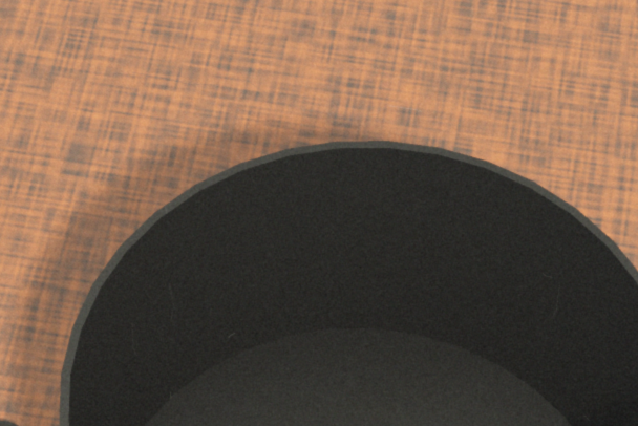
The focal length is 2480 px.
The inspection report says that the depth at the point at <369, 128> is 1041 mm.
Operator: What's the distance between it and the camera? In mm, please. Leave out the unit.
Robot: 1041
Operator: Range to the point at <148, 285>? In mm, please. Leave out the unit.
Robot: 888
